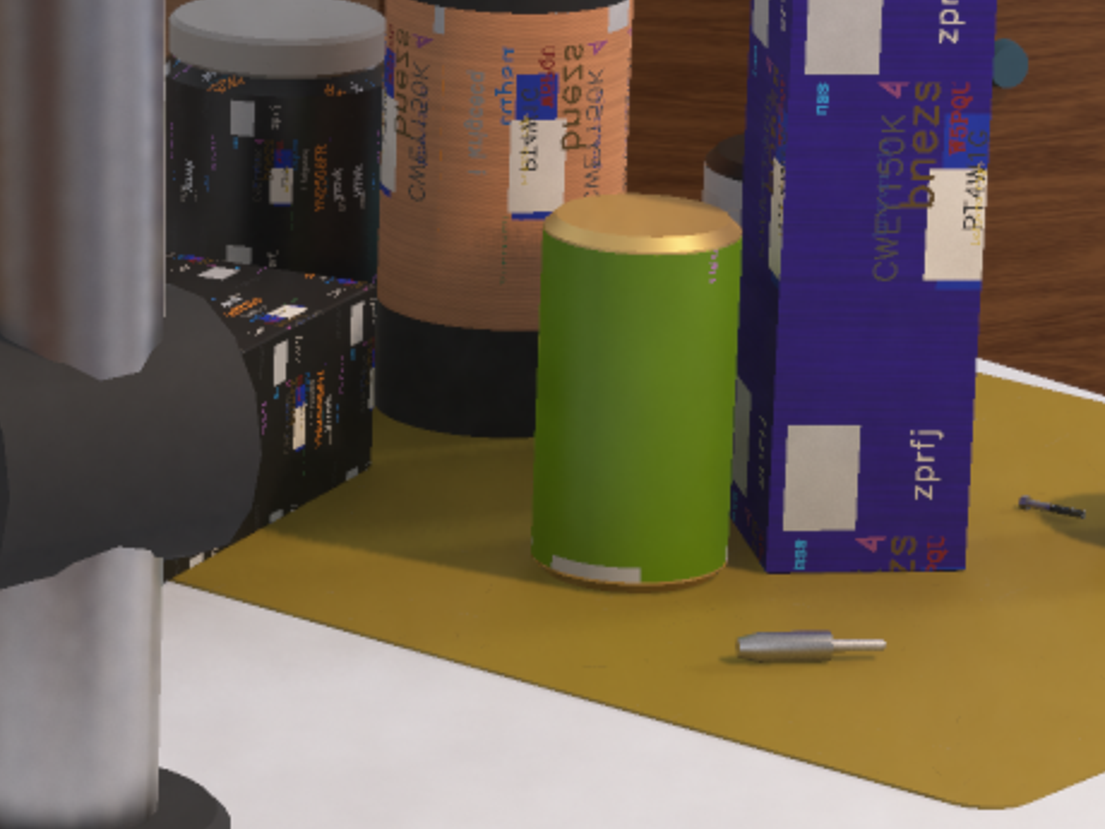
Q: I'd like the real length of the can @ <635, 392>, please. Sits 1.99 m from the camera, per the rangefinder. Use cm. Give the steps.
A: Distance: about 199.0 cm (from the question)
Endpoints: (628, 592), (643, 196)
Apparent size = sqrt((643 - 628)^2 + (592 - 196)^2) = 396 px
Focal length: about 6860 px
Real size = distance * apparent size / focal length = 199.0 * 396 / 6860 = 11.5 cm
